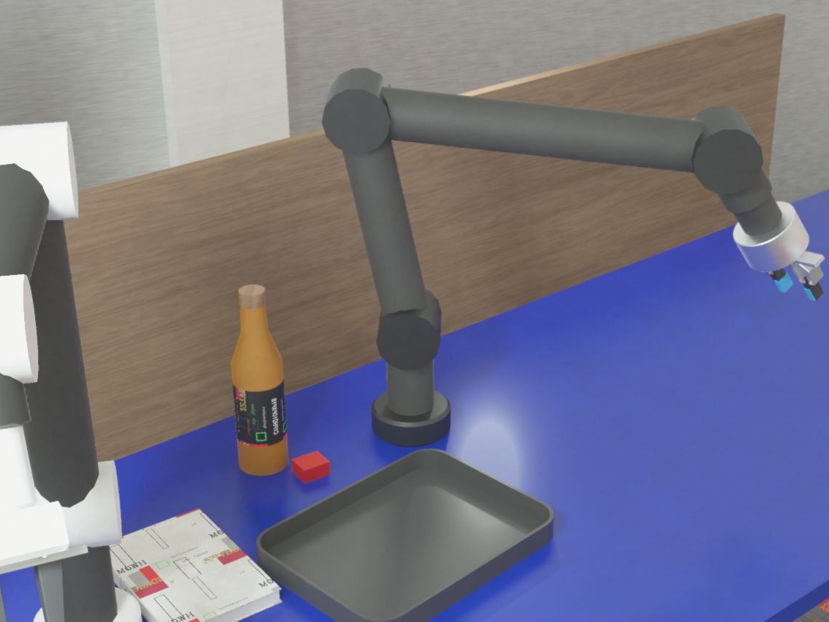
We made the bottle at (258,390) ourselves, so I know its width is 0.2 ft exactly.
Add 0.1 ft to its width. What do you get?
It works out to 0.3 ft.
